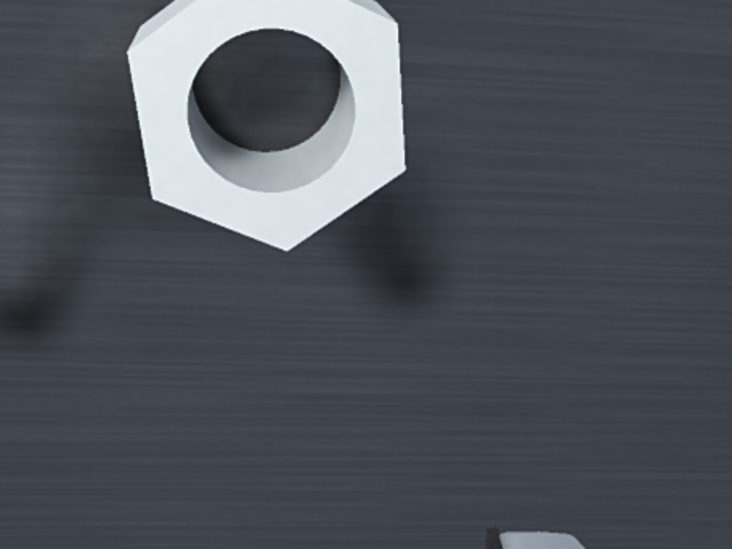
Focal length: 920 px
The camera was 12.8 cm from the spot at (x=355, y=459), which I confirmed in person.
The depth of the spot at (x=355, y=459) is 12.8 cm.
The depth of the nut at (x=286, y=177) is 9.9 cm.
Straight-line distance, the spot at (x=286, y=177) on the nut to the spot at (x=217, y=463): 4.6 cm.
